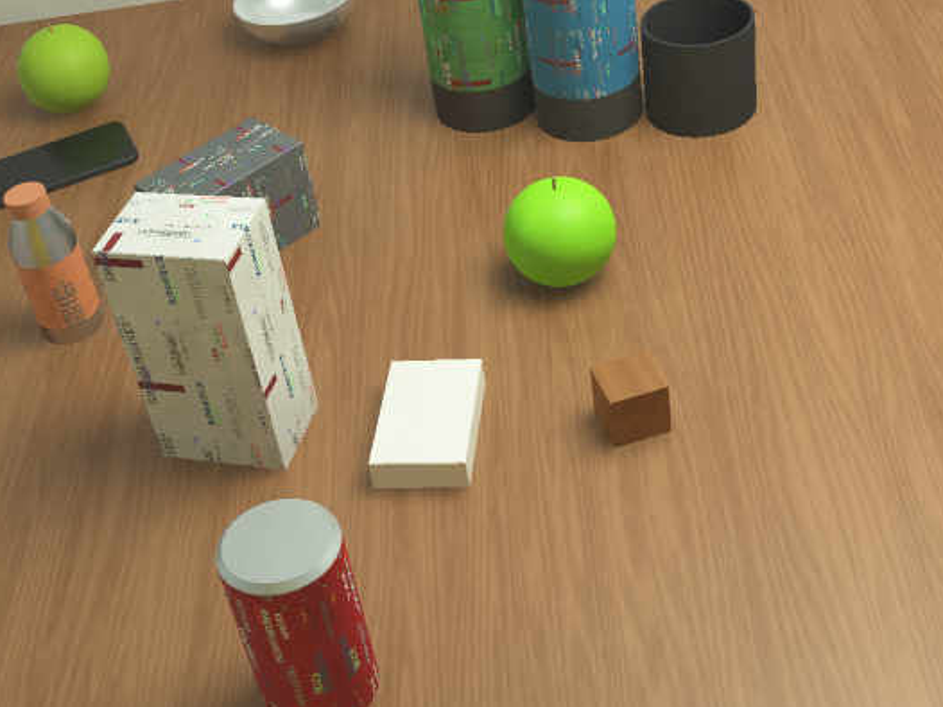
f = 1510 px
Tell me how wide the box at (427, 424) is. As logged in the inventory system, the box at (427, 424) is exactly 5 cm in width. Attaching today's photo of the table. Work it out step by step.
Physical size ≈ 5.0 cm (from the question)
So the width is 5.0 cm.
